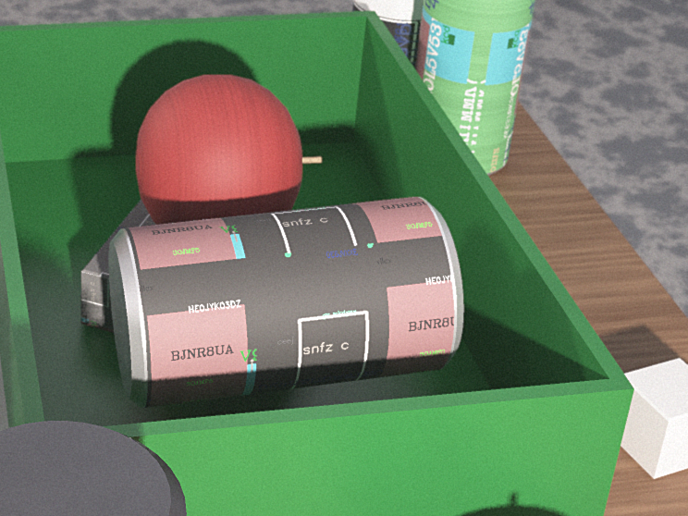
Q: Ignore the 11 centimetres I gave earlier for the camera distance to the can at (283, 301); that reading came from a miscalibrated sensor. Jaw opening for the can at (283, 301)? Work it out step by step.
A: Distance ≈ 54.0 cm
Opposite edges: (276, 212), (297, 387)
Size in the image = √((297 - 276)² + (387 - 212)²) = 176 px
Focal length ≈ 1480 px
True size = distance · size in the image / focal length = 54.0 · 176 / 1480 = 6.4 cm
